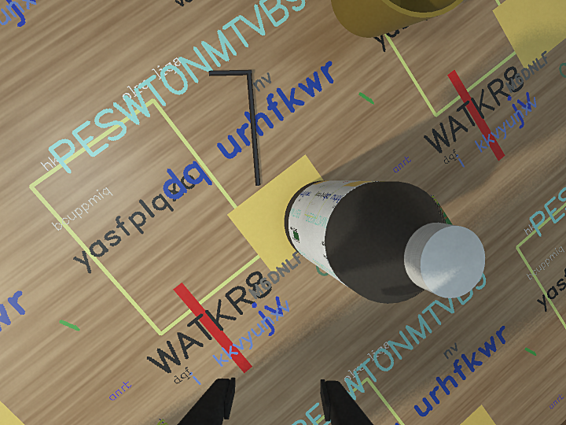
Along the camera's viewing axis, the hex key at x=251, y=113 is 12.2 inches out.
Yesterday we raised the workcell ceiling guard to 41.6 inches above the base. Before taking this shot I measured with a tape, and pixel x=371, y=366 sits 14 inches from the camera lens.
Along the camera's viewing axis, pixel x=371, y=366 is 14 inches out.
